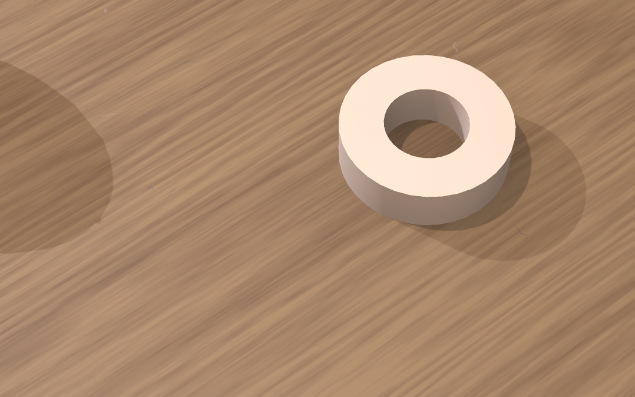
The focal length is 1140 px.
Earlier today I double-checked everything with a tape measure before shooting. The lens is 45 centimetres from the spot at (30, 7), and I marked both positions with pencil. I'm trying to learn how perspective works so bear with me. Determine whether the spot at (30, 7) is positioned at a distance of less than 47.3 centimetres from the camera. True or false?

True

